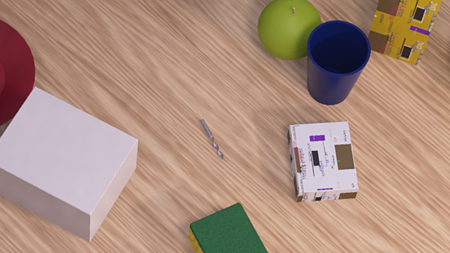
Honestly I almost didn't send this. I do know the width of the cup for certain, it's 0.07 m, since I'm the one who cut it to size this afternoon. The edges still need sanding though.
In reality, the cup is 0.07 m wide.
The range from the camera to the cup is 2.06 m.
